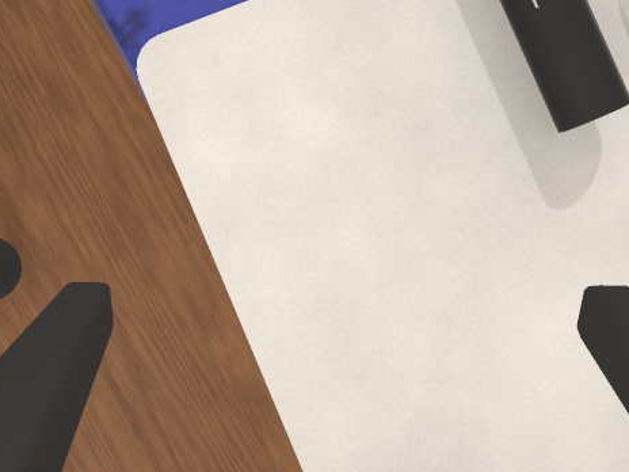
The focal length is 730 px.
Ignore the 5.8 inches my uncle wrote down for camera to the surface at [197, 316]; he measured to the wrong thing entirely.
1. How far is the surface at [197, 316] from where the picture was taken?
40.5 inches
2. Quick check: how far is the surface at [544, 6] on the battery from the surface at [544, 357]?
3.4 inches
